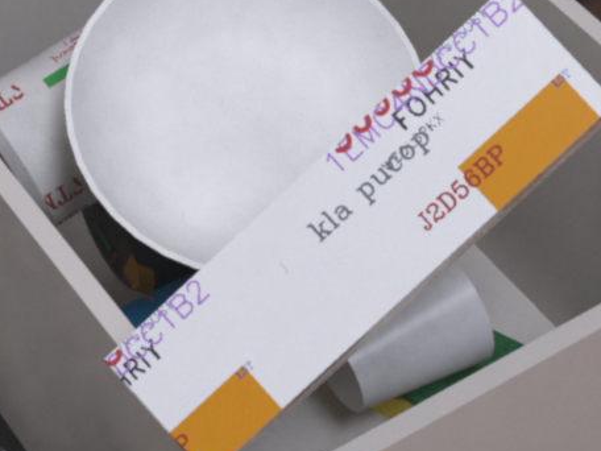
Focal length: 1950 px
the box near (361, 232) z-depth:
72.8 centimeters
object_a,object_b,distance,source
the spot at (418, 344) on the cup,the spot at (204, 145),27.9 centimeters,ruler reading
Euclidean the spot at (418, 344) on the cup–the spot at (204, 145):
27.9 centimeters
